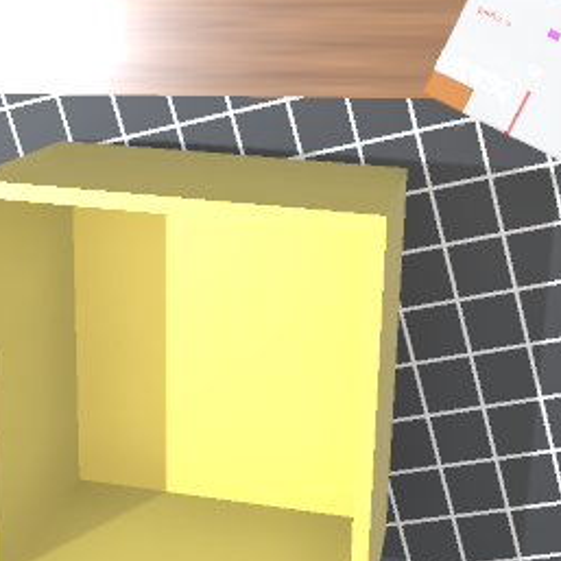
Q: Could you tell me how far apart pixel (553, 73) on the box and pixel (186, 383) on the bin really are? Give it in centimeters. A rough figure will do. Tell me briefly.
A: They're about 21 cm apart.
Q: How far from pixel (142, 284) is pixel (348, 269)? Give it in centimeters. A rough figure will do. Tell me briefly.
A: About 9 cm, straight-line.
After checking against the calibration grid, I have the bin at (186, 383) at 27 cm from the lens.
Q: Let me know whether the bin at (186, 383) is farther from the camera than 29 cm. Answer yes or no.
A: No.
